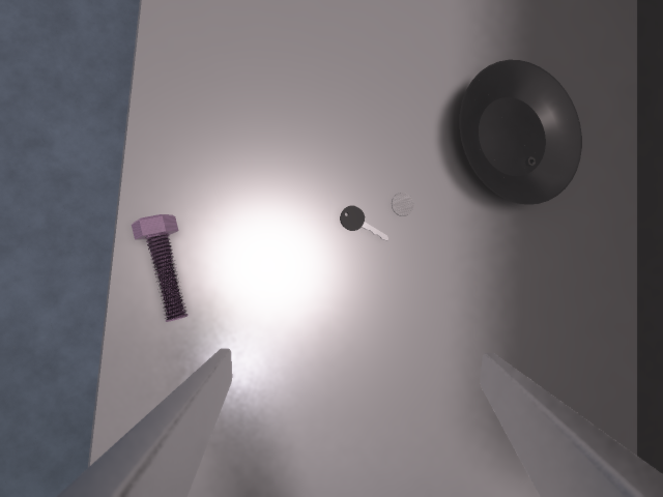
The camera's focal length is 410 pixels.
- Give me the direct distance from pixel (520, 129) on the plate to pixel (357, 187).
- I get 21.8 cm.
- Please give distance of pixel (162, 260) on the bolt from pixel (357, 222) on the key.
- I'd say 18.9 cm.
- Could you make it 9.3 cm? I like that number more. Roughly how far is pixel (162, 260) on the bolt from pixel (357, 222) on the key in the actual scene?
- My estimate is 18.9 cm.
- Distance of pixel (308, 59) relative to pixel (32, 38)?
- I get 83.6 cm.
